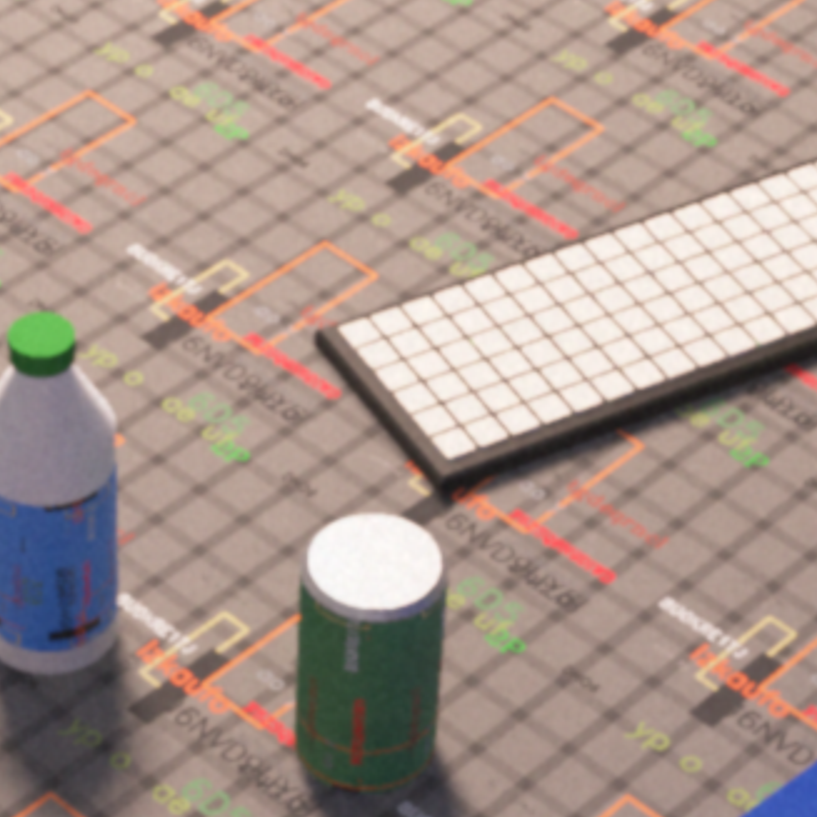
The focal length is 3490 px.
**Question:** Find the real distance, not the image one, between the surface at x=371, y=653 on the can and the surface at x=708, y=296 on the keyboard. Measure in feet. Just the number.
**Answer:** 1.3

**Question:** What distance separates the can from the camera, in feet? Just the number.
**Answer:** 5

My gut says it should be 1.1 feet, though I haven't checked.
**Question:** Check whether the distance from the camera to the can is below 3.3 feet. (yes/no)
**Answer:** no

